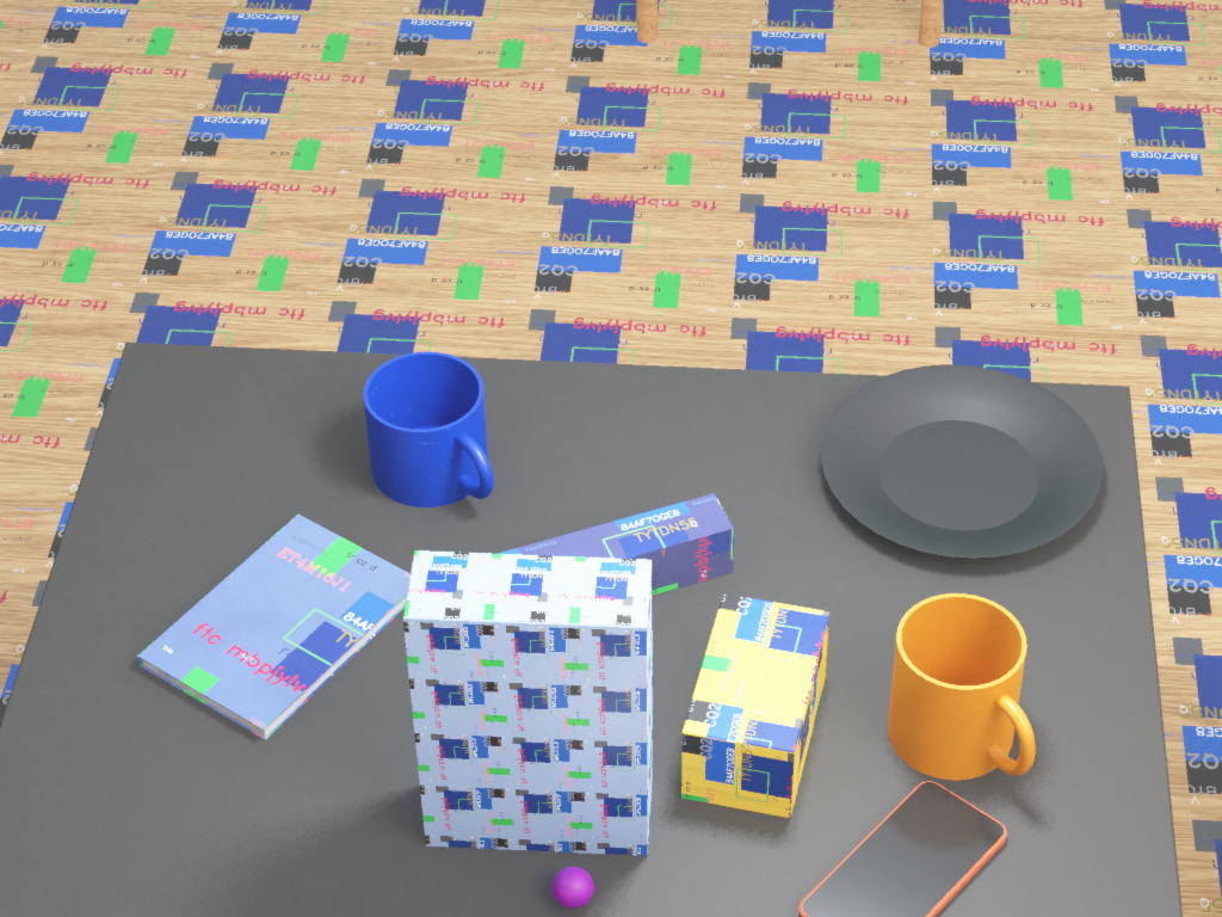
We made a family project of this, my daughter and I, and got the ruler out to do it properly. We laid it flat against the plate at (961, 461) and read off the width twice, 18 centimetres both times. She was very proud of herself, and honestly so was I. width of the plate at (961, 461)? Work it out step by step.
Actual size = 18.0 cm (your figure)
There's nothing to calculate: the width is 18.0 cm.
